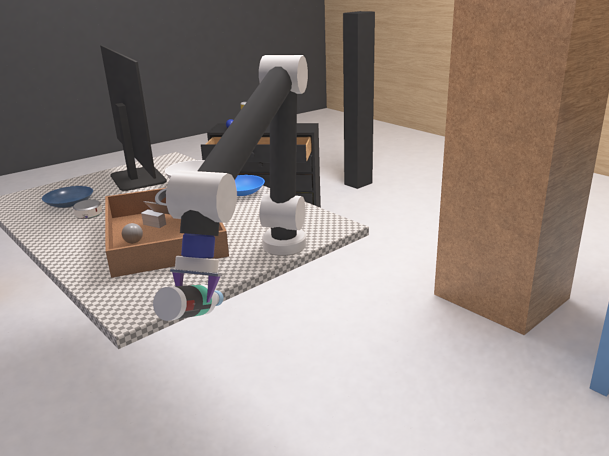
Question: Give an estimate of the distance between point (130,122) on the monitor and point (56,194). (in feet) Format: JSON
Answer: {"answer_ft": 1.2}

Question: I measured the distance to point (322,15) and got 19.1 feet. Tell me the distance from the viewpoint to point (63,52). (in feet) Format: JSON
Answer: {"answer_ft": 14.6}

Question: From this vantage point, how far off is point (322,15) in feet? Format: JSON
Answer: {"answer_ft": 19.1}

